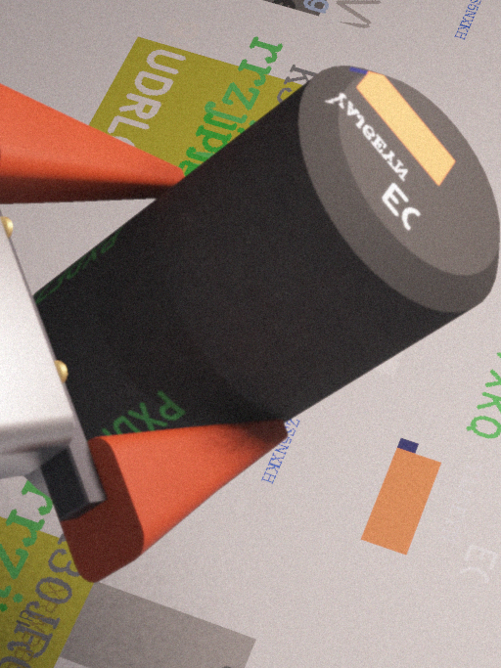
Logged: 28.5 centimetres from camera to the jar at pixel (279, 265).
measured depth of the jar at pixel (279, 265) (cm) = 28.5
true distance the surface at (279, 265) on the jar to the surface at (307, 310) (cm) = 0.9
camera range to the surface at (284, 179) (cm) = 28.2
